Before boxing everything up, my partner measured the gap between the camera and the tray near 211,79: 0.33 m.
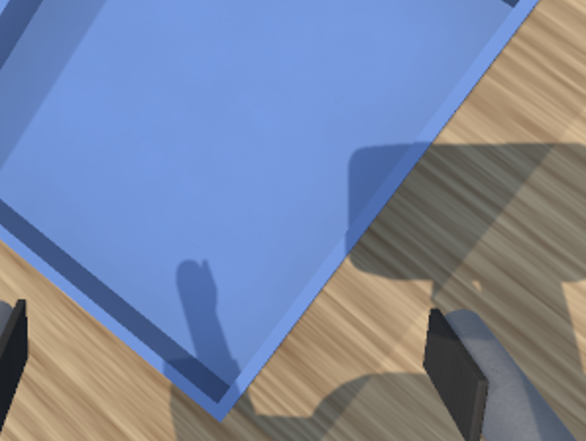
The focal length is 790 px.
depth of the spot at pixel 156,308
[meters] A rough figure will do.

The z-distance from the camera to the spot at pixel 156,308 is 0.34 m.

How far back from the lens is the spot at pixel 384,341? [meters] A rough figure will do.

Measured from the camera, the spot at pixel 384,341 is 0.33 m away.

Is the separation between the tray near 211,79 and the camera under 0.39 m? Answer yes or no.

yes

